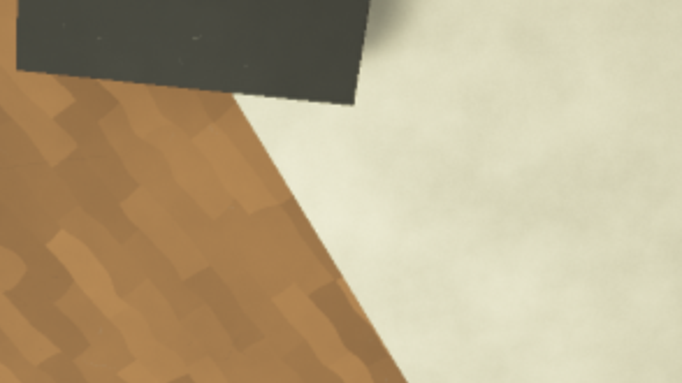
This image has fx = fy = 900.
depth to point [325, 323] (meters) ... 0.408
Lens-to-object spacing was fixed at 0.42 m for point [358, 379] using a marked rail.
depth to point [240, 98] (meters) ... 0.373
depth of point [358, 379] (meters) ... 0.42
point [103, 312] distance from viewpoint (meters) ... 0.397
